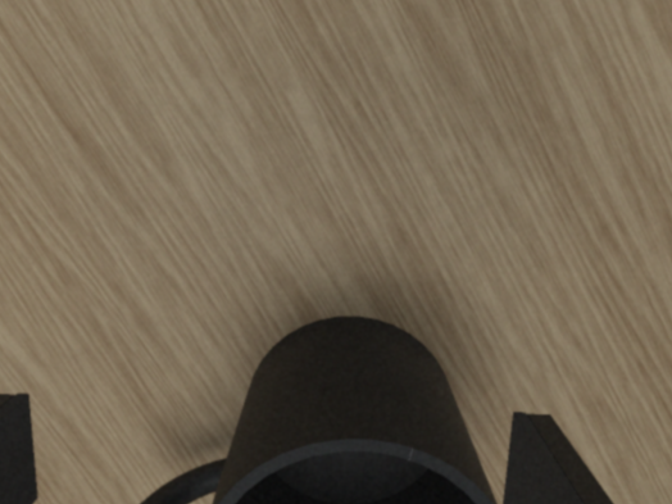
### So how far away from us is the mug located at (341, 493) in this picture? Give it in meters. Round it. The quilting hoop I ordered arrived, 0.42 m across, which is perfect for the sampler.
~0.23 m

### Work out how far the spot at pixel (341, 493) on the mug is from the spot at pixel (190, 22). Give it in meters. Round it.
~0.17 m

